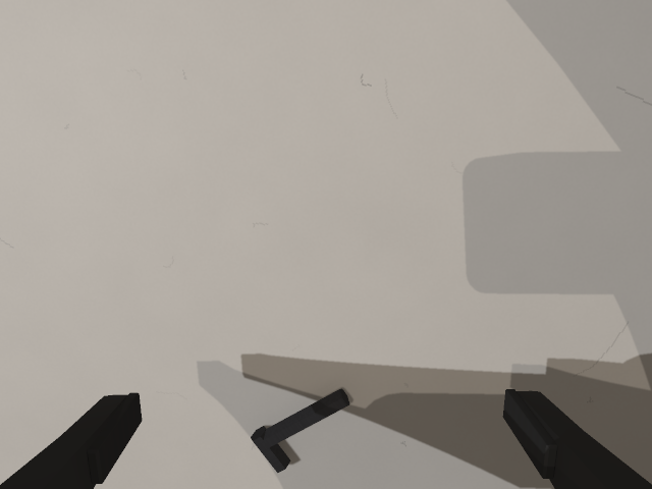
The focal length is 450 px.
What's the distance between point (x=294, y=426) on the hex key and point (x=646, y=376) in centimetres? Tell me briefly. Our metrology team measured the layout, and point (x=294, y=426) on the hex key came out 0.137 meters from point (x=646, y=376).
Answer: Straight line: 13.7 centimetres.
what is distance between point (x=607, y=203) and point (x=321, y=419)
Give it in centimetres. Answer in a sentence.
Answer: It comes to 13.2 centimetres.
